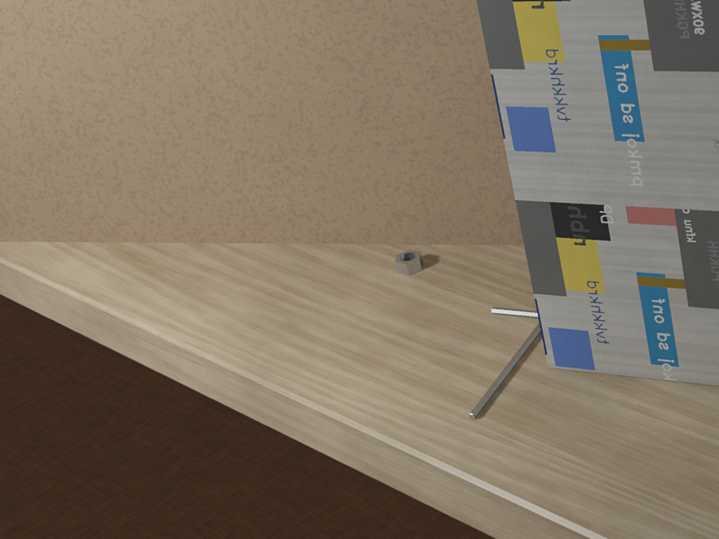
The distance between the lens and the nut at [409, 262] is 903 millimeters.
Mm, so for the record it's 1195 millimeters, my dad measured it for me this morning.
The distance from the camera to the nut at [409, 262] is 1195 millimeters.
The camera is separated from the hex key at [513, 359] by 1071 millimeters.
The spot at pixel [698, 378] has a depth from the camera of 1010 millimeters.
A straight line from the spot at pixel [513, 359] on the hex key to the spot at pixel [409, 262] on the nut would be 150 millimeters long.
